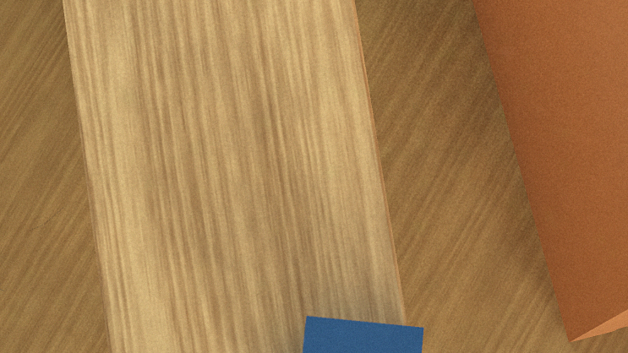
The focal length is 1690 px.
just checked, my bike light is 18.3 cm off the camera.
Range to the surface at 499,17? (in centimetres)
Approximately 63.1 cm.
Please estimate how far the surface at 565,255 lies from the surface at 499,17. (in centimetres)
Approximately 9.2 cm.
